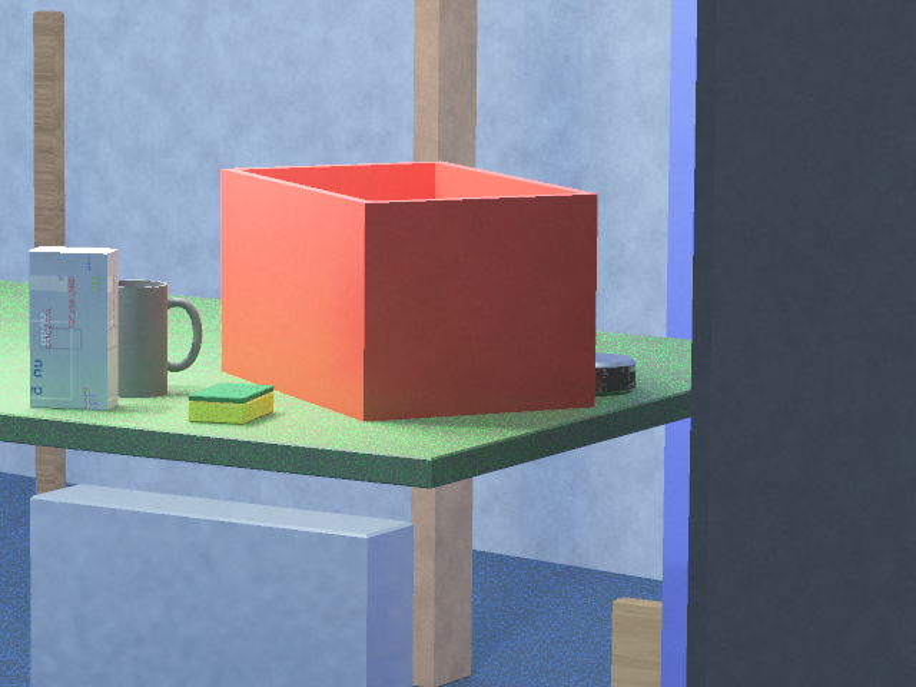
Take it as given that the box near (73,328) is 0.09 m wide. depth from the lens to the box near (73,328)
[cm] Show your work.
True span: about 9.0 cm (given)
Opposite edges: (31, 328), (118, 327)
Apparent span = sqrt((118 - 31)^2 + (328 - 327)^2) = 87 px
Focal length: about 4200 px
Depth = focal length * true span / apparent span = 4200 * 9.0 / 87 = 434.5 cm
